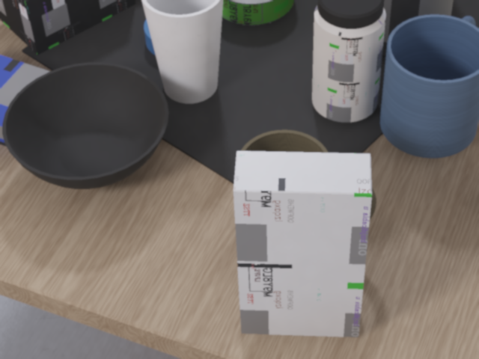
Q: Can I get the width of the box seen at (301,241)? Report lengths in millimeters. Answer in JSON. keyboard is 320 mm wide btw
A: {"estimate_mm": 90}
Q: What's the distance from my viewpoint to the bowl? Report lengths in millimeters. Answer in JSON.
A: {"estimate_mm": 960}
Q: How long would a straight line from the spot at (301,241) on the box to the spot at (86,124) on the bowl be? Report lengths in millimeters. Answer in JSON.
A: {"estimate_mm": 314}
